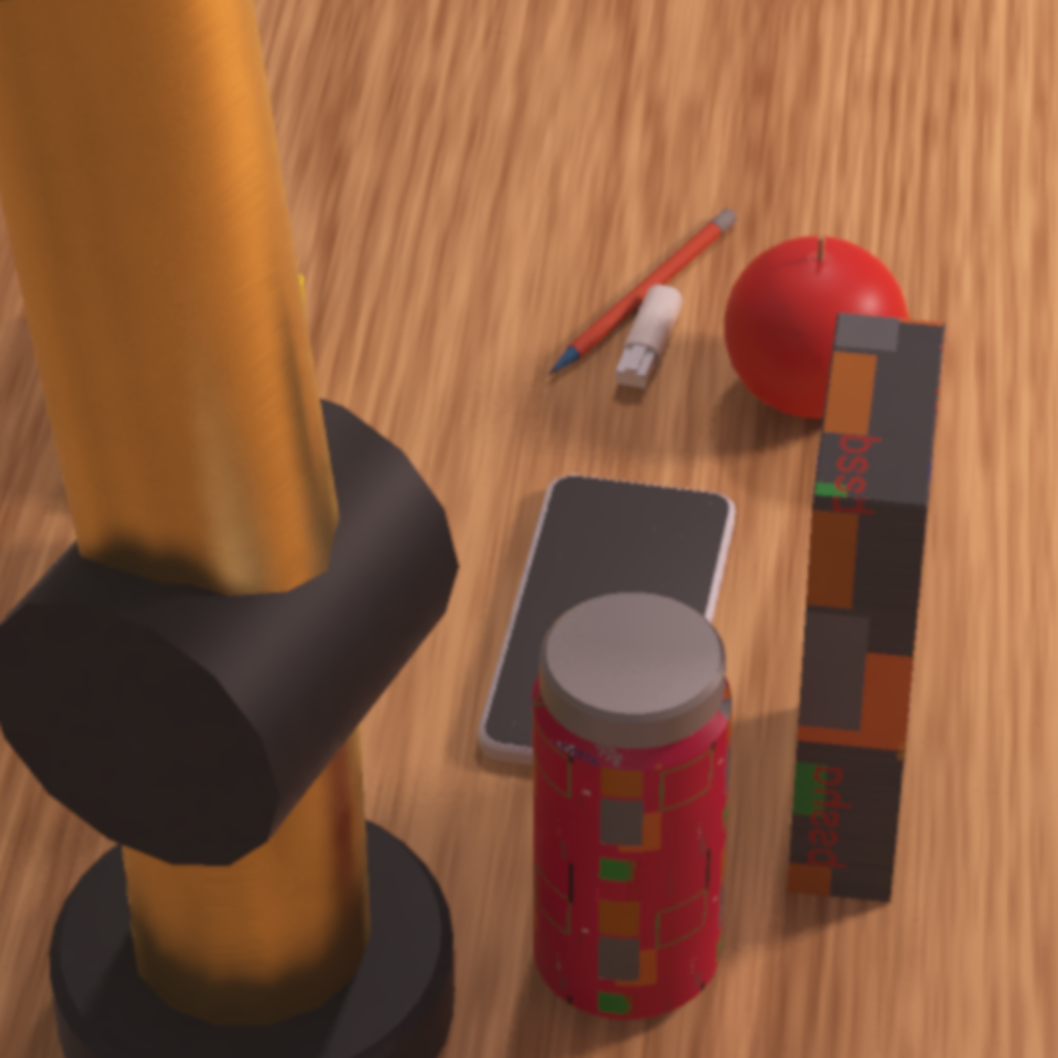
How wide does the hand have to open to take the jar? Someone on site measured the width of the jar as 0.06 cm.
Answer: That 0.06 cm doesn't fit this picture. I'd estimate 0.06 m.
